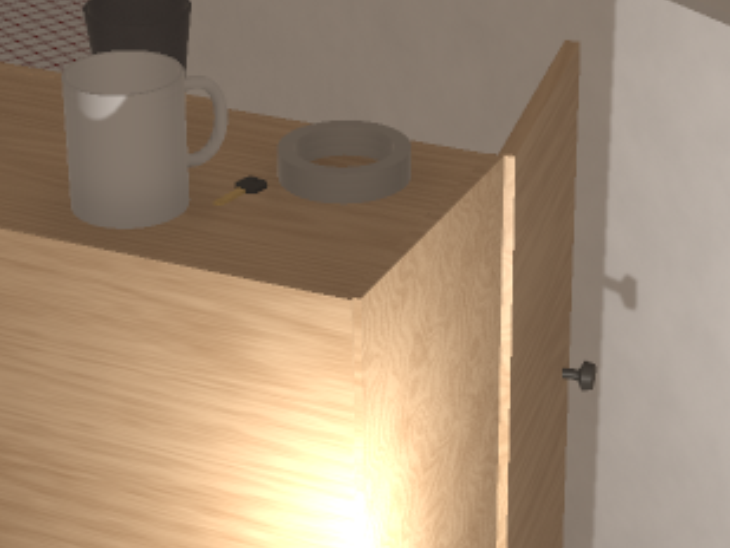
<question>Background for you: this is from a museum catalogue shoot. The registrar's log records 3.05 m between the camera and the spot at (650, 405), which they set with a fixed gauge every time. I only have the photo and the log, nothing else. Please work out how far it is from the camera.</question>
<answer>3.05 m</answer>
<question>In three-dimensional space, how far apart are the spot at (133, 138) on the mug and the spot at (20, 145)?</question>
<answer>0.25 m</answer>
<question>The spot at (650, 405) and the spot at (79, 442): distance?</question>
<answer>0.98 m</answer>
